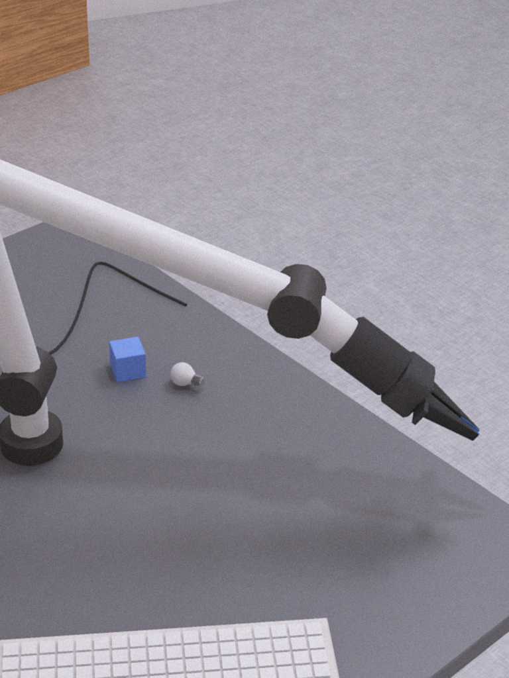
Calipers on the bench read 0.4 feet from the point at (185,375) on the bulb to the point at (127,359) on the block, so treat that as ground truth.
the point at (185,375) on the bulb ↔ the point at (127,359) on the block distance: 0.4 feet
